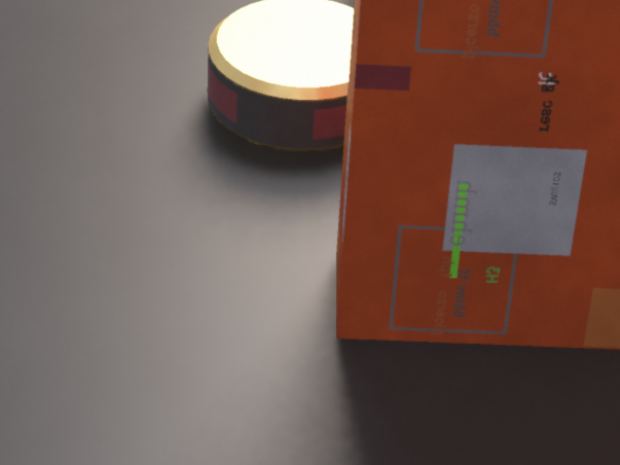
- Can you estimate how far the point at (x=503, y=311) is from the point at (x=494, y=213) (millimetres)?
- 48 millimetres
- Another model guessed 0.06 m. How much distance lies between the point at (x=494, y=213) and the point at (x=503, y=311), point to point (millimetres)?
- 48 millimetres
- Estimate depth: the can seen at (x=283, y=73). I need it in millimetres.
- 823 millimetres
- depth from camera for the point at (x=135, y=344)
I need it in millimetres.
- 730 millimetres
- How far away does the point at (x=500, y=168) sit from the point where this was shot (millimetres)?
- 686 millimetres
